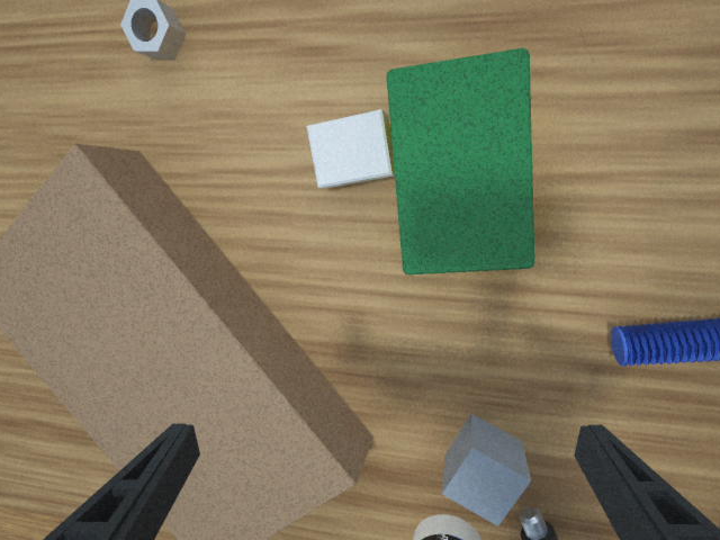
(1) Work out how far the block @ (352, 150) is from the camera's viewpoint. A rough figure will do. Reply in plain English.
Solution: It's 0.2 metres away.
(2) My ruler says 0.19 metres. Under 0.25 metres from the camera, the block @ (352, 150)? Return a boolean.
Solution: True
